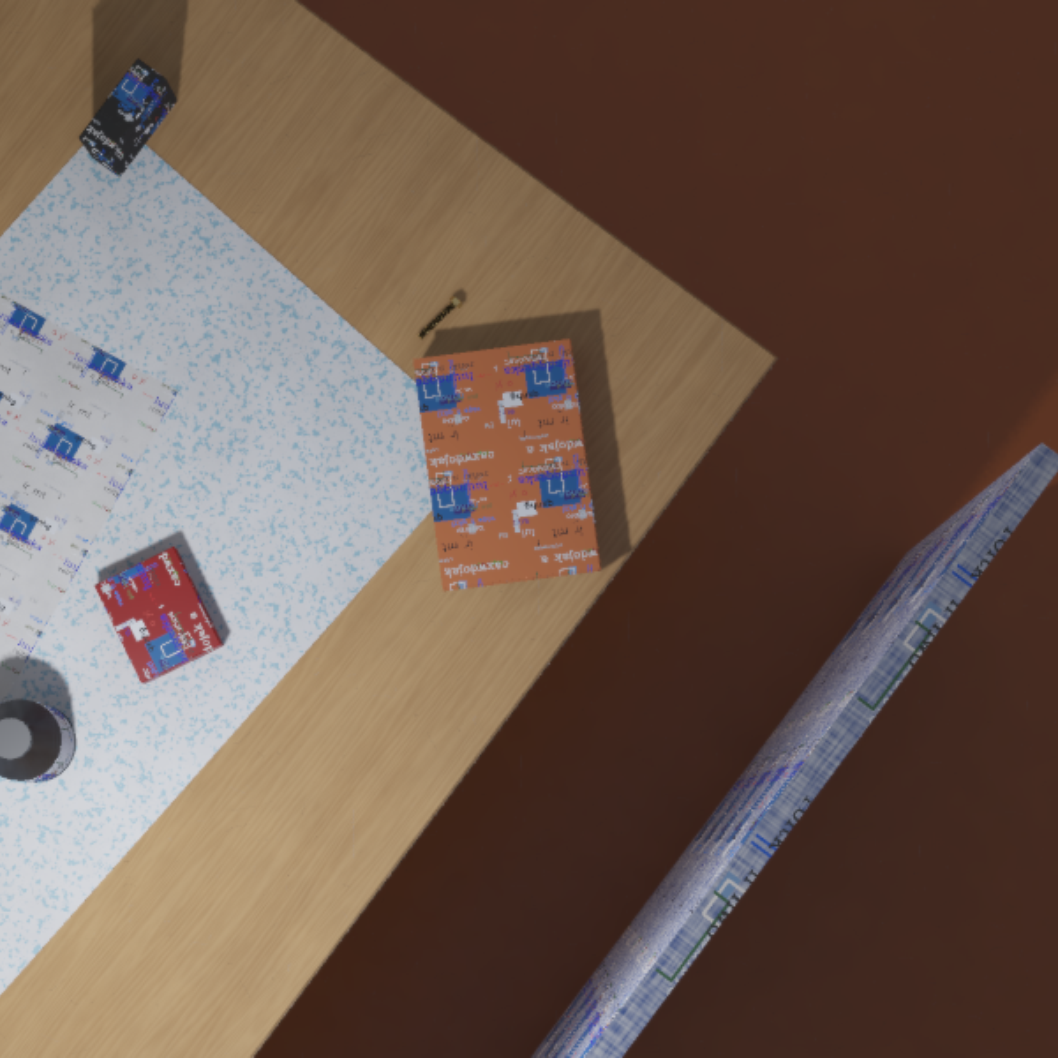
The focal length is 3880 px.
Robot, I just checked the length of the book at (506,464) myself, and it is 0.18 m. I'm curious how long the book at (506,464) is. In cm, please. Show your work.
True size = 18.0 cm (from the question)
So the length is 18.0 cm.
